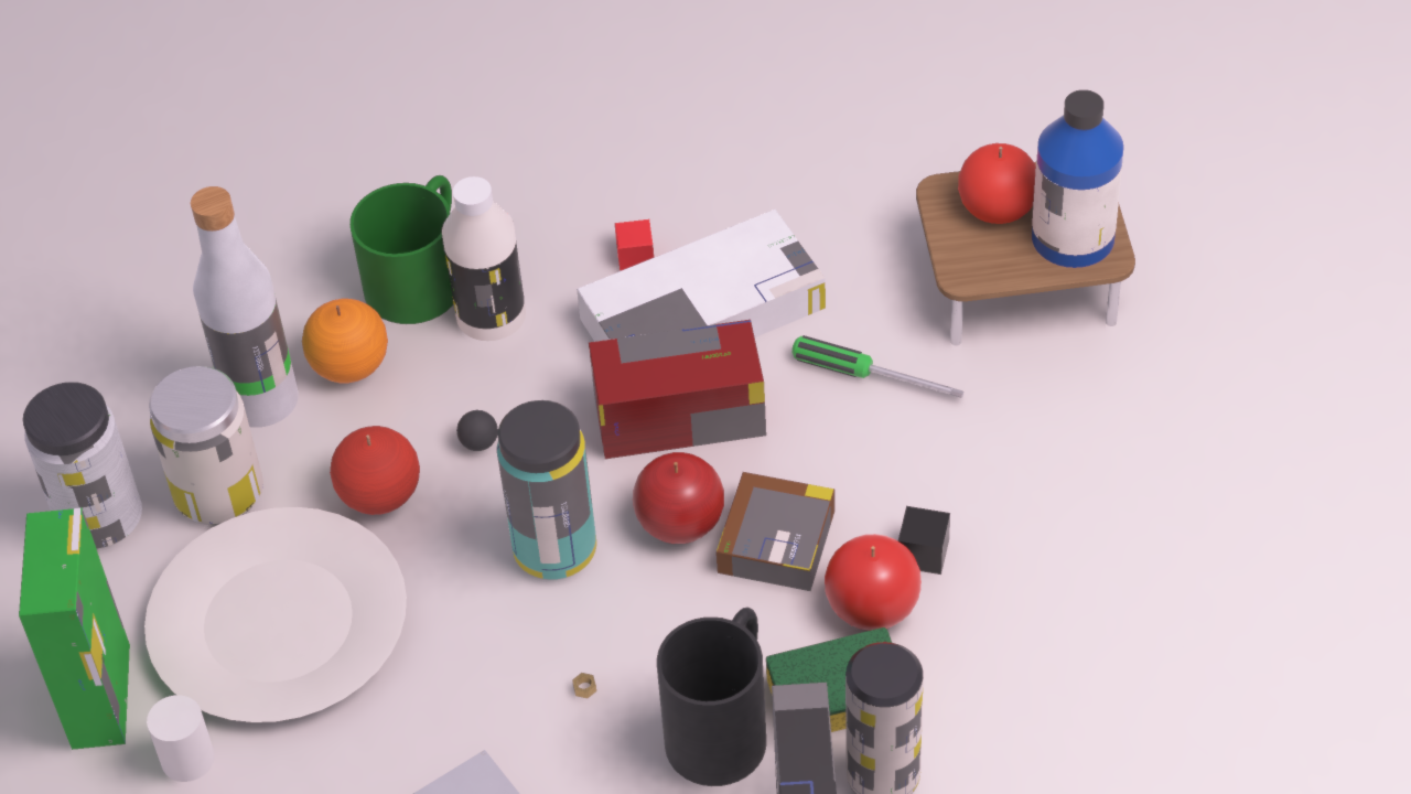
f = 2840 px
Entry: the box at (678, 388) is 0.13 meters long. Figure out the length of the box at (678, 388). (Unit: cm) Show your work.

Real size ≈ 13.0 cm, as given
So the length is 13.0 cm.
